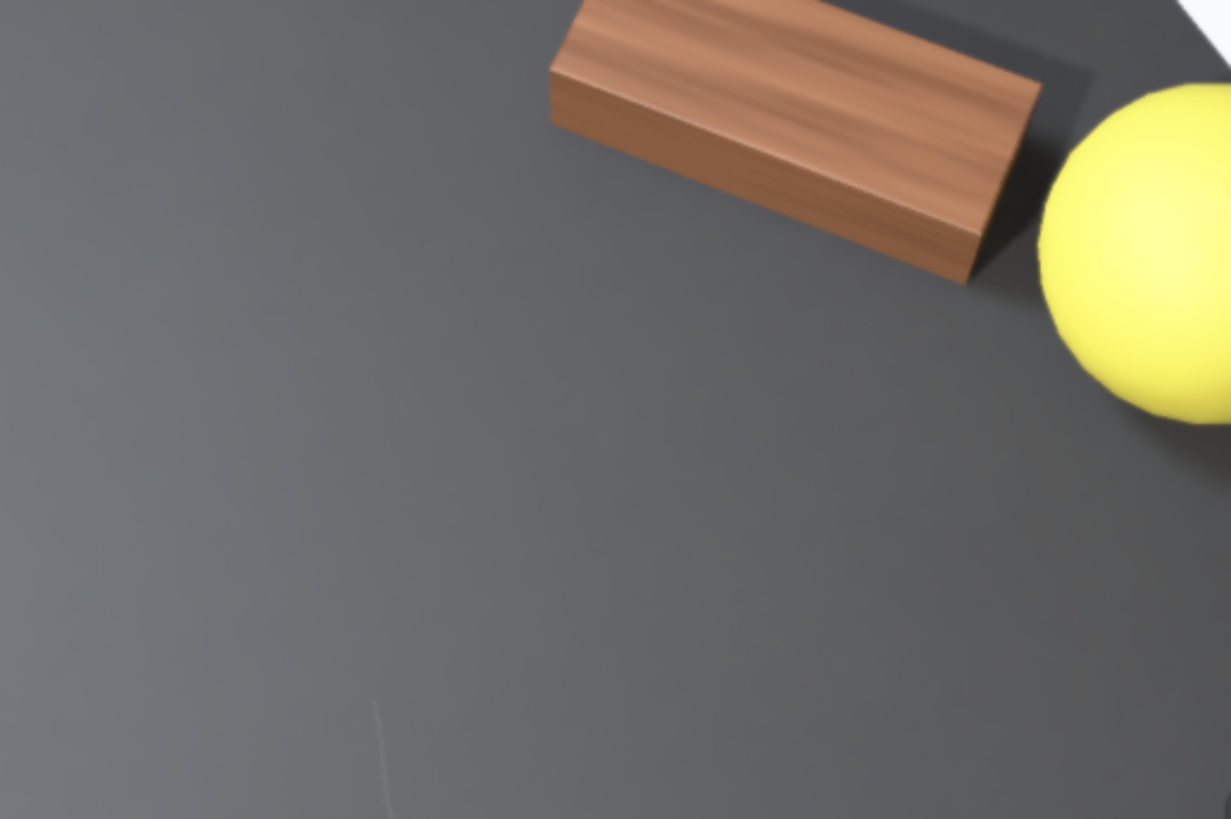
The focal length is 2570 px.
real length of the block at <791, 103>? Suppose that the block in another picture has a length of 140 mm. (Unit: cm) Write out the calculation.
Distance from the camera ≈ 60.0 cm
Endpoints: (577, 18), (1006, 185)
Size in the image = √((1006 − 577)² + (185 − 18)²) = 460 px
Physical size = distance from the camera × size in the image / focal length = 60.0 × 460 / 2570 = 10.7 cm
